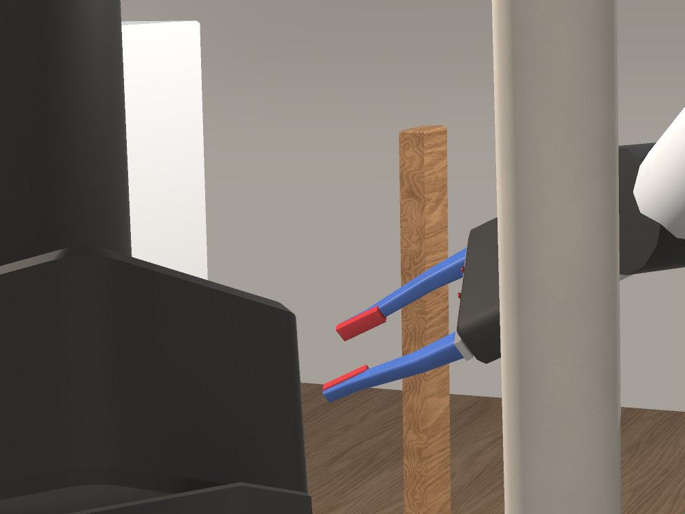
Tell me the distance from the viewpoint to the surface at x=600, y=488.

~63.4 centimeters

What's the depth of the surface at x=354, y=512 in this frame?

~459.4 centimeters

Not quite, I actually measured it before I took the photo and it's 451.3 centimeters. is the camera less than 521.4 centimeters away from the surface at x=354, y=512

yes

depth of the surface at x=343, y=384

~133.7 centimeters

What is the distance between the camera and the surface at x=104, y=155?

~23.7 centimeters

